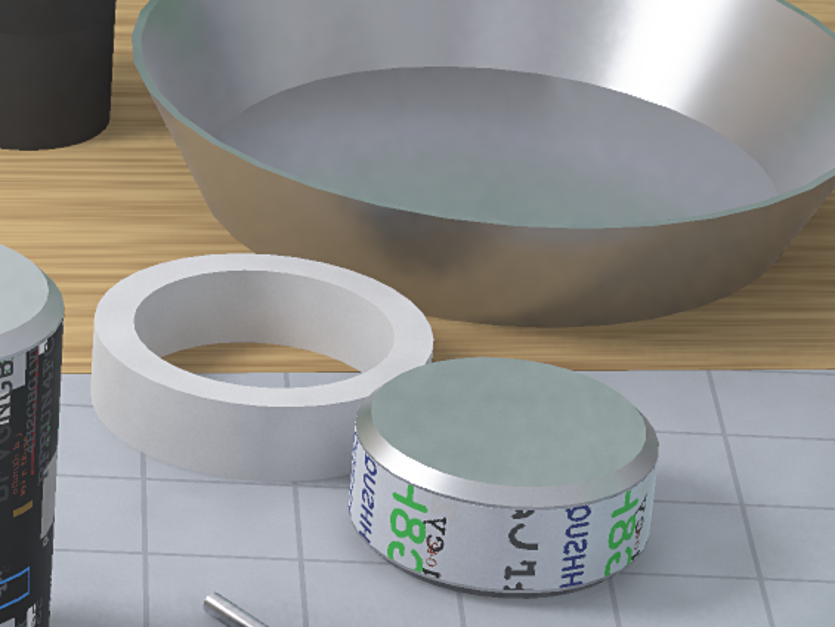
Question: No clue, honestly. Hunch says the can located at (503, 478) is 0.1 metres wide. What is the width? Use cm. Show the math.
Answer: Distance from the camera ≈ 127.4 cm
Endpoints: (352, 462), (654, 493)
Span in the image = √((654 − 352)² + (493 − 462)²) = 304 px
Focal length ≈ 4620 px
Real span = distance from the camera × span in the image ÷ focal length = 127.4 × 304 ÷ 4620 = 8.4 cm
